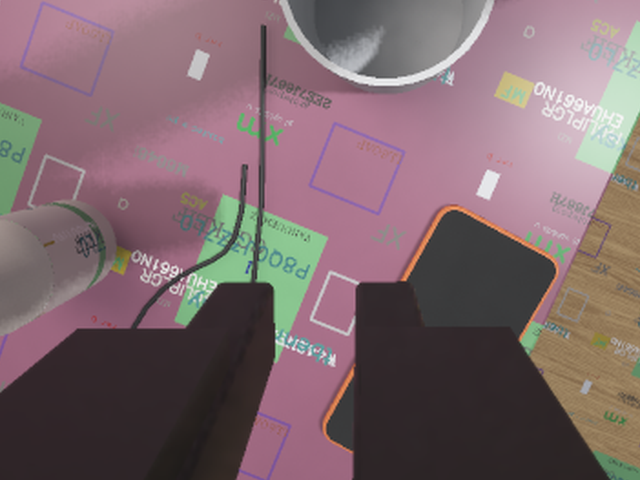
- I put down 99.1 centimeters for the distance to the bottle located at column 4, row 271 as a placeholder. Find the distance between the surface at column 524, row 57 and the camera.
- About 36.2 centimeters.
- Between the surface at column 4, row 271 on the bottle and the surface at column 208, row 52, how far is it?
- About 15.7 centimeters.
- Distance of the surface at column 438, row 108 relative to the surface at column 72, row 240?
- About 20.7 centimeters.
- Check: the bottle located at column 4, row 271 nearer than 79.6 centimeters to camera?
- Yes.
